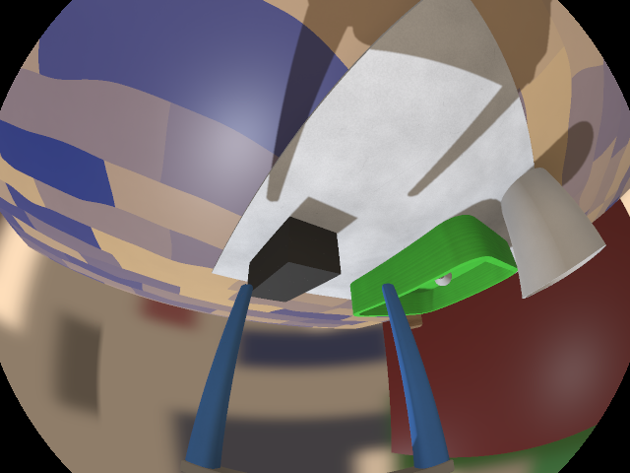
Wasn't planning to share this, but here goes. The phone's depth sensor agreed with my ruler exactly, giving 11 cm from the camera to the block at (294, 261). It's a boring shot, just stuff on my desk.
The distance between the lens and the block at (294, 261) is 11 cm.
